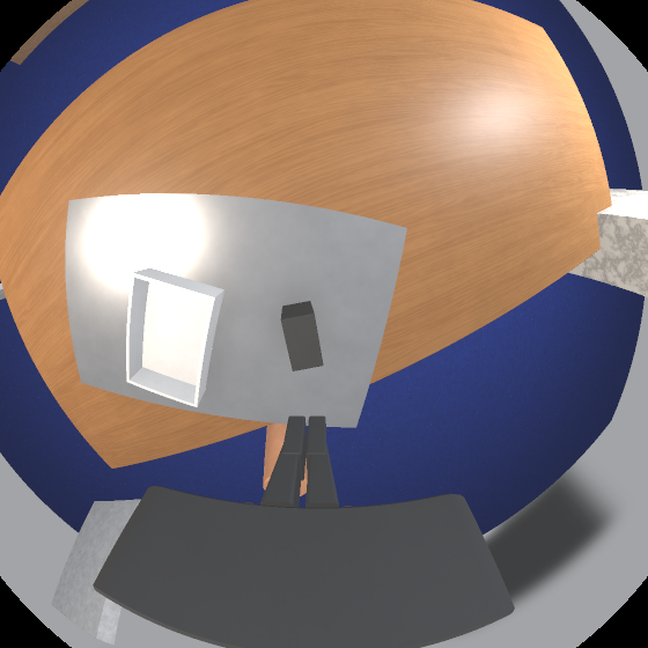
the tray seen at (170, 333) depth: 31.2 centimeters
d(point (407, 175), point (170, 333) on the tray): 38.9 centimeters
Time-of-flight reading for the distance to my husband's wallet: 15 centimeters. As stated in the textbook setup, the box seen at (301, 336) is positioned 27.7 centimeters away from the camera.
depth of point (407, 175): 28.8 centimeters
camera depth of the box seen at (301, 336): 27.7 centimeters
